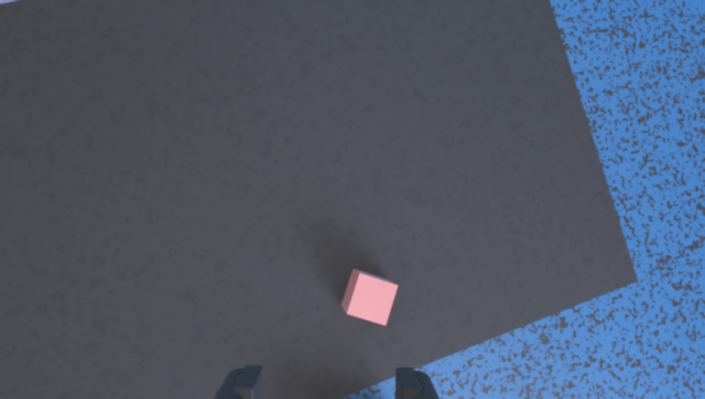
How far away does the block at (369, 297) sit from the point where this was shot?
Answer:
~254 mm
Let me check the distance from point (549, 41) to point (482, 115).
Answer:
~90 mm
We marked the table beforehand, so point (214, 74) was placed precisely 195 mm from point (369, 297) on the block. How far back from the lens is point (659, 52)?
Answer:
~346 mm
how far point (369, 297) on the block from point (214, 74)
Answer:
195 mm
